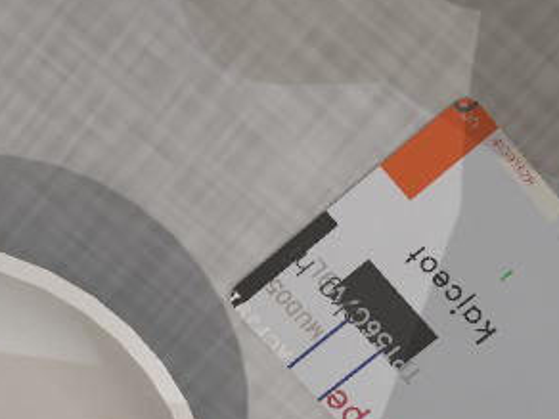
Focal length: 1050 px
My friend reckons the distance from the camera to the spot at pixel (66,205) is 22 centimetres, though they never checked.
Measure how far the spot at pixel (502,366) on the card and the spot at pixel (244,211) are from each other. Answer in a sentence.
The vector from the spot at pixel (502,366) on the card to the spot at pixel (244,211) has a length of 5.1 centimetres.
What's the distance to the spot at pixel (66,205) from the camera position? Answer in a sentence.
The distance from the camera to the spot at pixel (66,205) is 18 centimetres.
